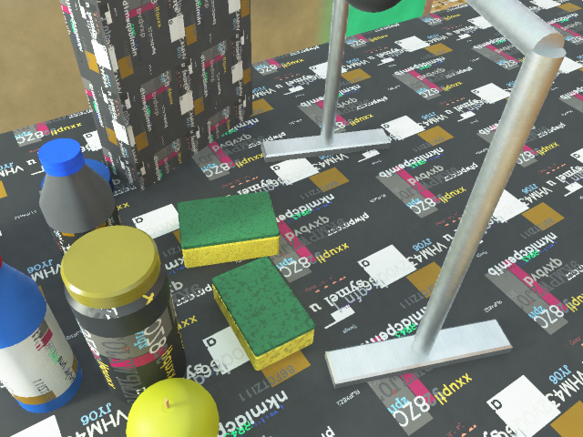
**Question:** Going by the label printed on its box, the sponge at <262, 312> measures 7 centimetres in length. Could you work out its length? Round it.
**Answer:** 7 centimetres

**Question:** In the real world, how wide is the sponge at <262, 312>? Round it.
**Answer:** 5 centimetres

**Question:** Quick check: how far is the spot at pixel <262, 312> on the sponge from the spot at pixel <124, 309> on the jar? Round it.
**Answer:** 11 centimetres

